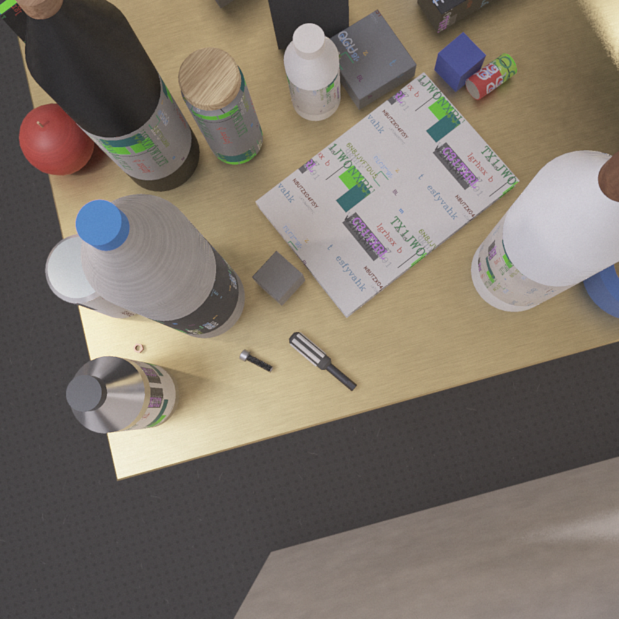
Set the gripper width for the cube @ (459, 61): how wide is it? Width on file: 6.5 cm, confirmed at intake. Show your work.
Actual size = 6.5 cm, as given
Answer: 6.5 cm
